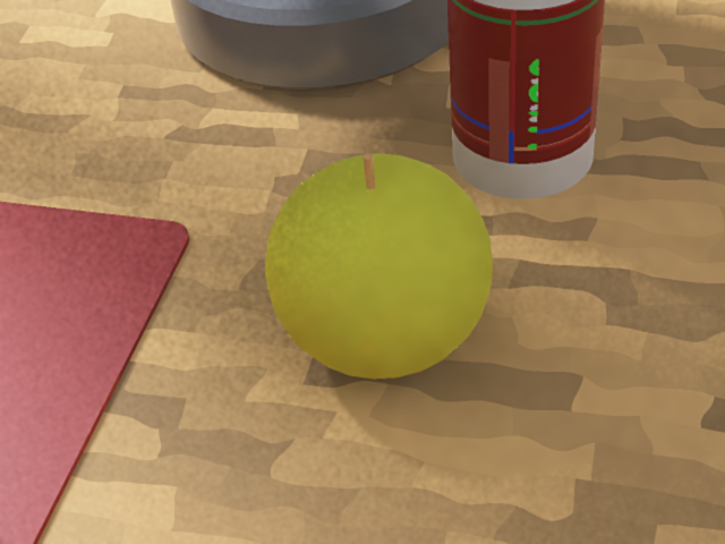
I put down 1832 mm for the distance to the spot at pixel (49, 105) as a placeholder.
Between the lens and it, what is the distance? It's roughly 451 mm from the lens.
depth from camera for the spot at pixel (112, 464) Close to 327 mm.
